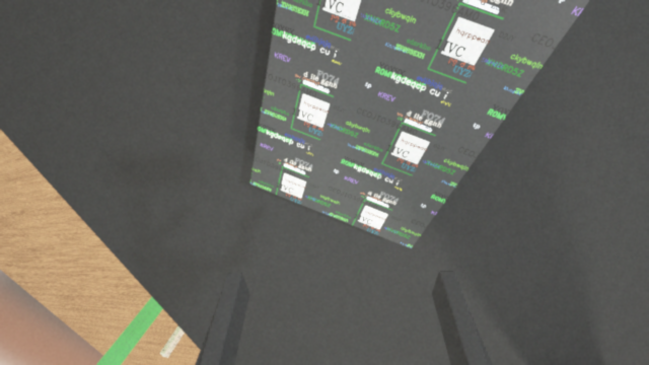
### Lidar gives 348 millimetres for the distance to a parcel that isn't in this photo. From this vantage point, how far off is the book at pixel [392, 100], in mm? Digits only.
214

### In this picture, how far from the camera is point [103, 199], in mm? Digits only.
441

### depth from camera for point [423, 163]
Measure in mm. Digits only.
235

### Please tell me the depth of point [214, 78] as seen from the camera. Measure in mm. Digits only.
282

